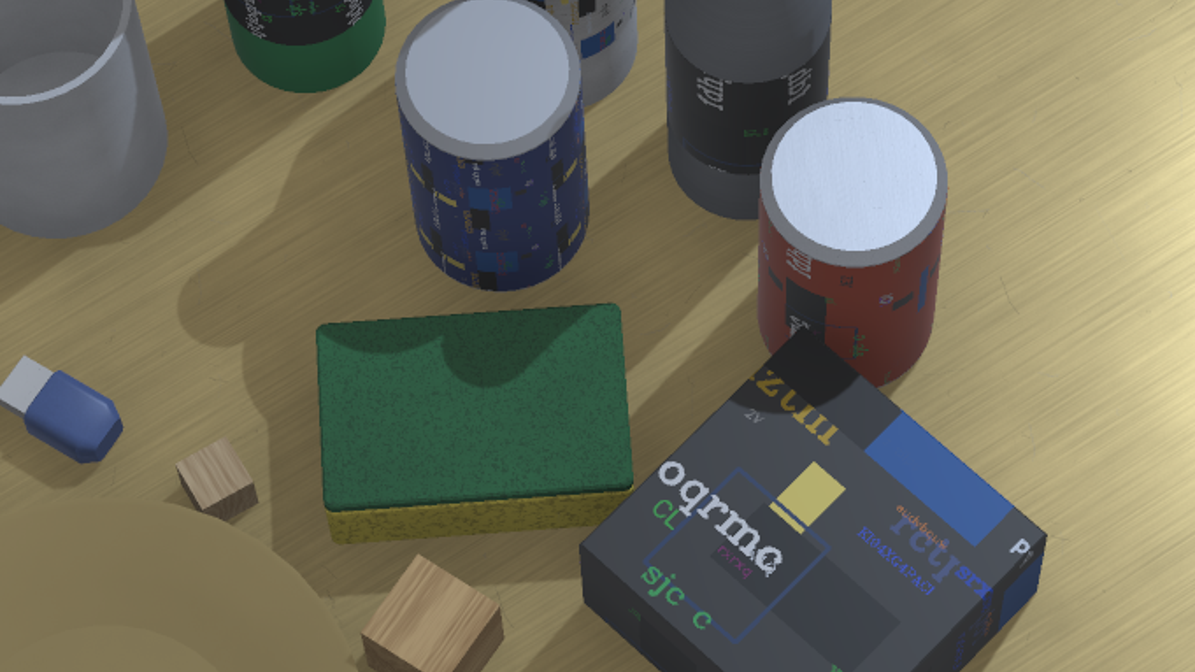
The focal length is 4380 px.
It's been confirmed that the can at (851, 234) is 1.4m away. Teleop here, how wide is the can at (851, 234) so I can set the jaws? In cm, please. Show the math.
Depth = 140.0 cm (given)
Endpoints: (759, 230), (941, 249)
Size in the image = sqrt((941 - 759)^2 + (249 - 230)^2) = 183 px
Actual size = depth * size in the image / focal length = 140.0 * 183 / 4380 = 5.8 cm
